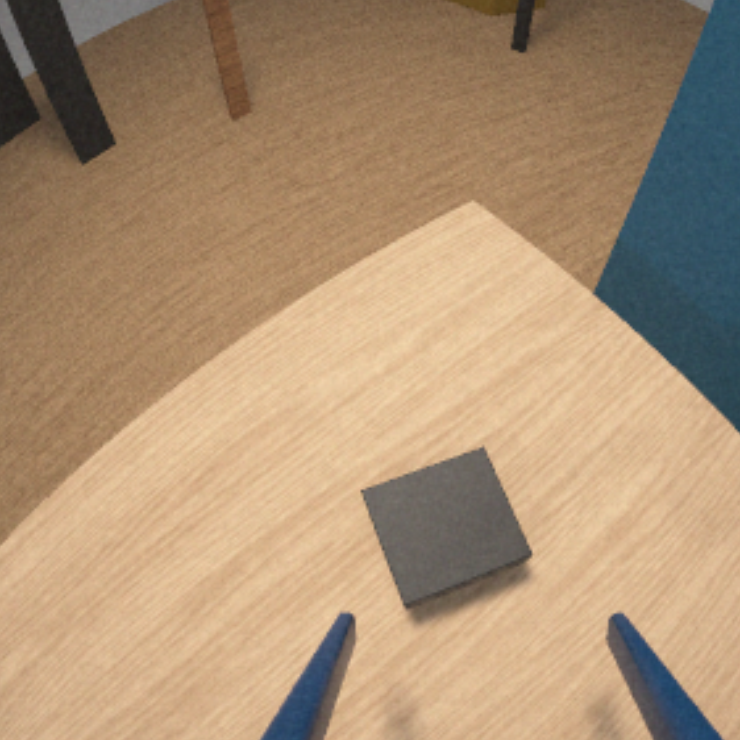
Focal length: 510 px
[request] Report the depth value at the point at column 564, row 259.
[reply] Roughly 53.6 inches.
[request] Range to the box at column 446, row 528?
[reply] Roughly 9.2 inches.
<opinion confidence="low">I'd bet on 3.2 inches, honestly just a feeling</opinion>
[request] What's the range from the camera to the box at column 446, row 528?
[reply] Roughly 9.2 inches.
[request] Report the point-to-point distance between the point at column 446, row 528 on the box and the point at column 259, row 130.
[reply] Roughly 77.3 inches.
